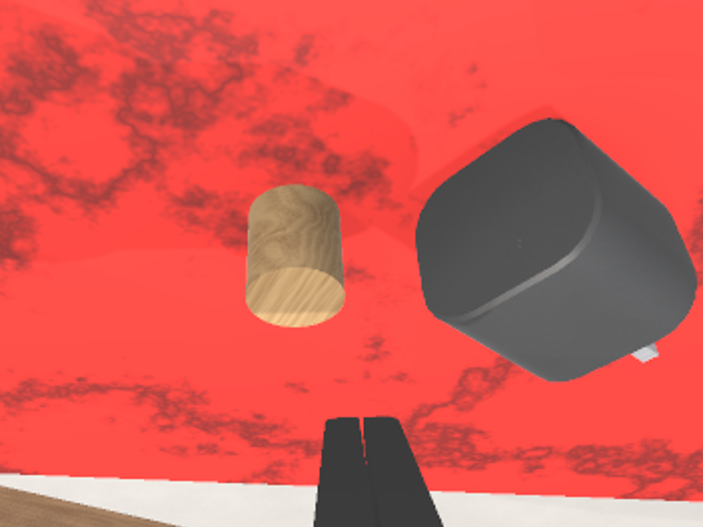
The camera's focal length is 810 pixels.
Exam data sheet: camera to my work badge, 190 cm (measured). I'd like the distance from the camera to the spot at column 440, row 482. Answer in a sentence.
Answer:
Measured from the camera, the spot at column 440, row 482 is 31.3 cm away.
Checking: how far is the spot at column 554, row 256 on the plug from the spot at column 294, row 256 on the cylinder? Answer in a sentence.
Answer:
The straight-line distance between the spot at column 554, row 256 on the plug and the spot at column 294, row 256 on the cylinder is 5.3 cm.
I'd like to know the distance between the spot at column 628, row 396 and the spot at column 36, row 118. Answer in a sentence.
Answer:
A straight line from the spot at column 628, row 396 to the spot at column 36, row 118 would be 20 cm long.
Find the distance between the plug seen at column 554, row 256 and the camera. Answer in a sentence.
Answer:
The camera is separated from the plug seen at column 554, row 256 by 15.3 cm.
